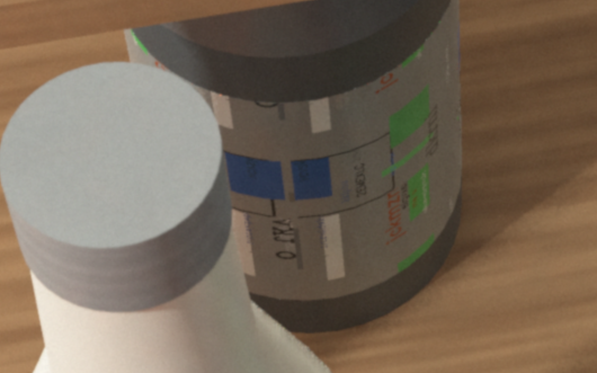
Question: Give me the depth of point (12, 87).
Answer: 24.9 inches or so.

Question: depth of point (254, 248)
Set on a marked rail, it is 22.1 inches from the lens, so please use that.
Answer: The stated value is 22.1 inches.

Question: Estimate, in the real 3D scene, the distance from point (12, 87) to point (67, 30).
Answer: It comes to 8.6 inches.

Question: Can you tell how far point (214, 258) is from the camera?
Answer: The camera is 14.2 inches from point (214, 258).

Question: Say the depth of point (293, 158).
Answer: The camera is 20.8 inches from point (293, 158).

